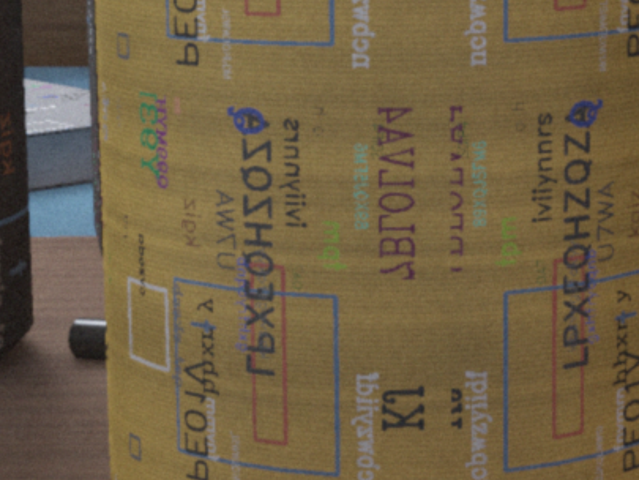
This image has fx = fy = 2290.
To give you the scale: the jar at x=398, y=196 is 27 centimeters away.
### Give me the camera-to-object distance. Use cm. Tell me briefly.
Depth: 27 centimeters.

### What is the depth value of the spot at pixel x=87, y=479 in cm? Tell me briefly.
37.6 centimeters.

